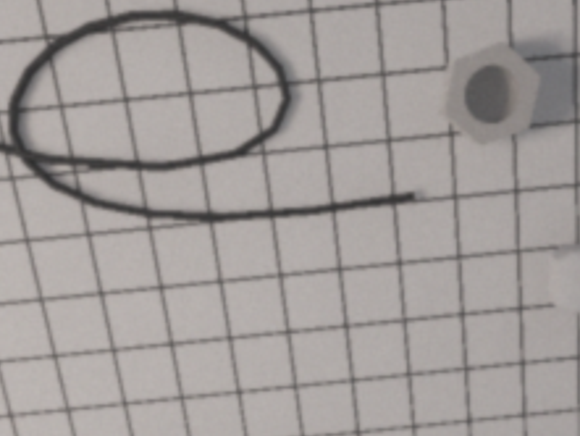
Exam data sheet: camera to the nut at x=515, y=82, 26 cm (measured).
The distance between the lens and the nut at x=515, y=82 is 26 cm.
